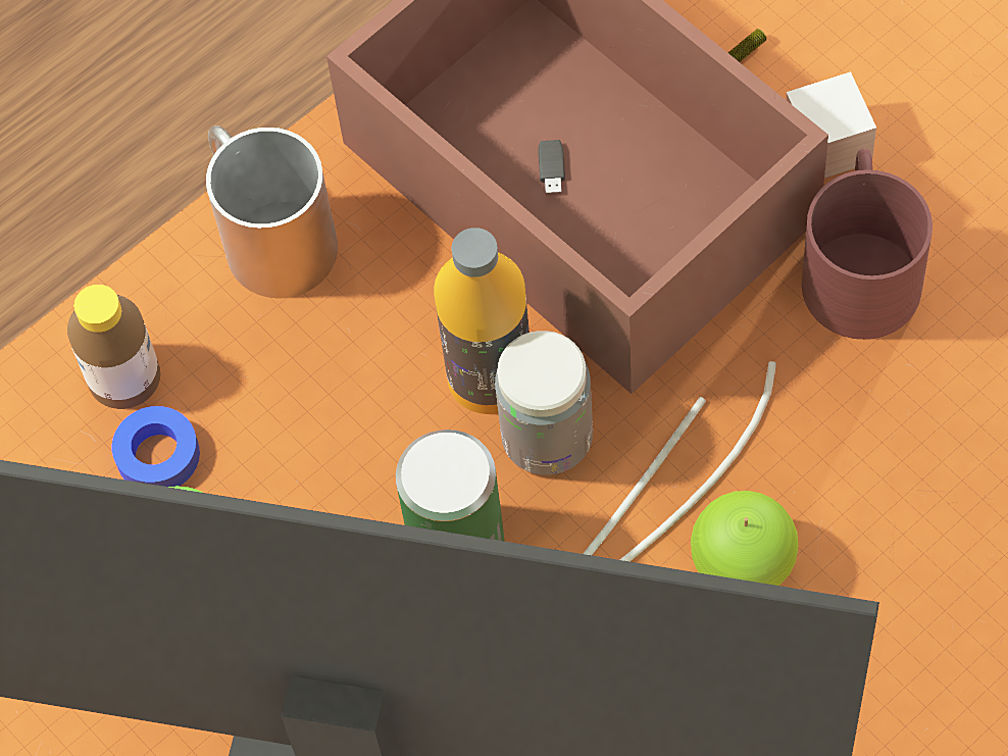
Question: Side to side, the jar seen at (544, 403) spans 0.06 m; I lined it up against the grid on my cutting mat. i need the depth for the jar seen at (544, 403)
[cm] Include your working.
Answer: True span ≈ 6.0 cm (given)
Opposite edges: (497, 408), (591, 397)
Span in the image = √((591 − 497)² + (408 − 397)²) = 95 px
Focal length ≈ 2860 px
Distance from the camera = focal length × true span ÷ span in the image = 2860 × 6.0 ÷ 95 = 180.6 cm
